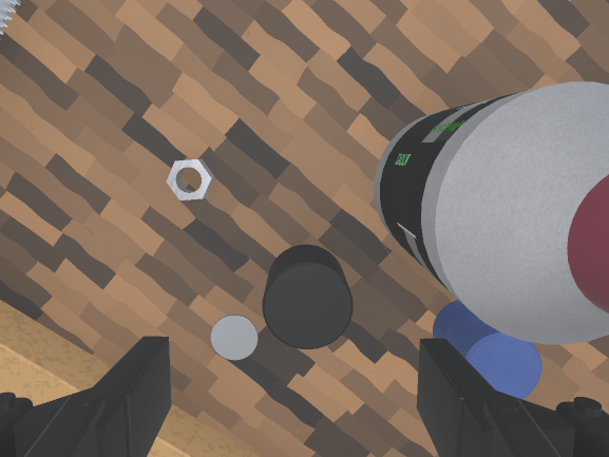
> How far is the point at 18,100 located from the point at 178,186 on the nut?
75mm
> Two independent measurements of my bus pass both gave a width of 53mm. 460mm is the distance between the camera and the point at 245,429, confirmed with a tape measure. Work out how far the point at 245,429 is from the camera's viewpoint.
460mm
